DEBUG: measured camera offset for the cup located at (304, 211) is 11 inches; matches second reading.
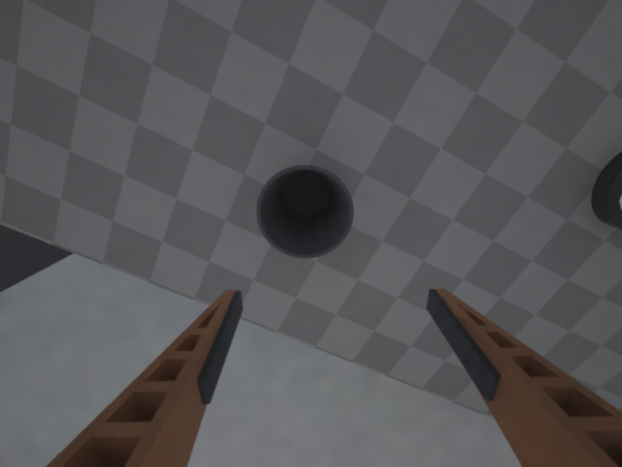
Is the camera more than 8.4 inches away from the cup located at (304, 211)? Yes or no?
Yes.

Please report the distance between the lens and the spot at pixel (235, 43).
9.1 inches.

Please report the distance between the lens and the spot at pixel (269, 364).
27.7 inches.

